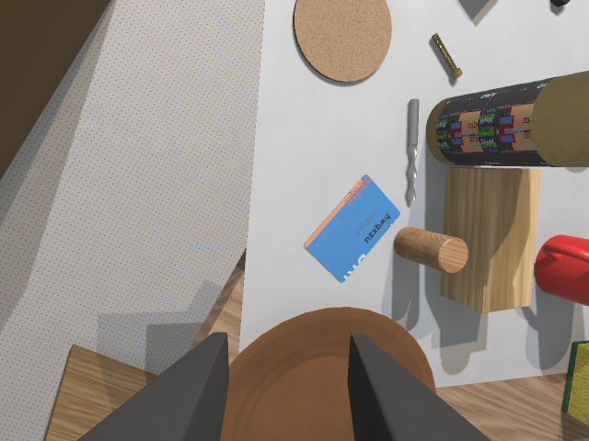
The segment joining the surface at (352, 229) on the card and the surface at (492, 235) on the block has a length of 120 millimeters.
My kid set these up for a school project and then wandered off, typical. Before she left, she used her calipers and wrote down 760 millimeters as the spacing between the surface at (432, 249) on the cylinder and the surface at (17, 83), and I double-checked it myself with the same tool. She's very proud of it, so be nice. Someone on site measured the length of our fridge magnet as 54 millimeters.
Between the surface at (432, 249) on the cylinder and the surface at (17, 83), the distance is 760 millimeters.
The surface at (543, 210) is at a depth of 495 millimeters.
